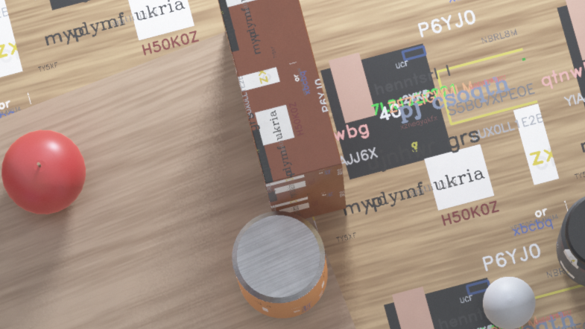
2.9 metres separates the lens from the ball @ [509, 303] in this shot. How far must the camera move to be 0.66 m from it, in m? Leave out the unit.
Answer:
2.24
